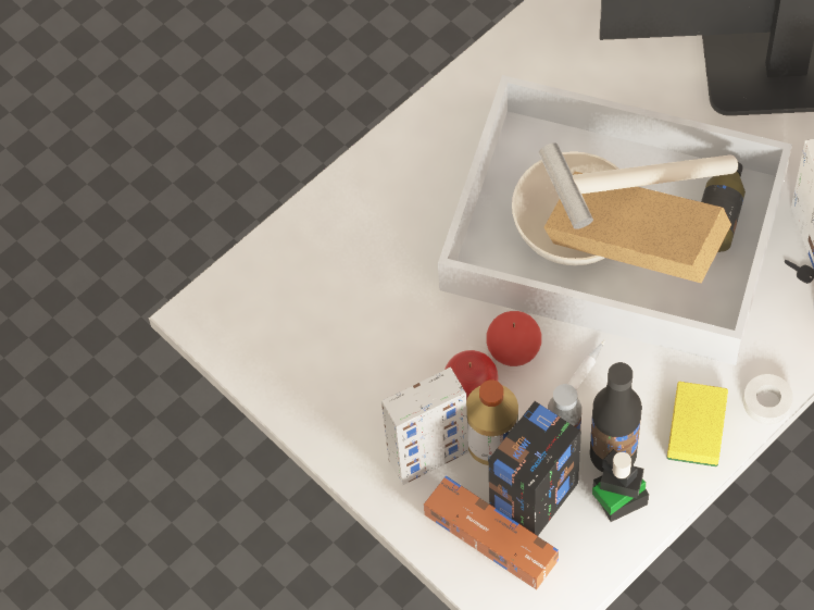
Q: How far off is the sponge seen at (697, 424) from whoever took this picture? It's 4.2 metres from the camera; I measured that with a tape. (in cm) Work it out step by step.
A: Depth ≈ 420.0 cm, as given
So the depth is 420.0 cm.
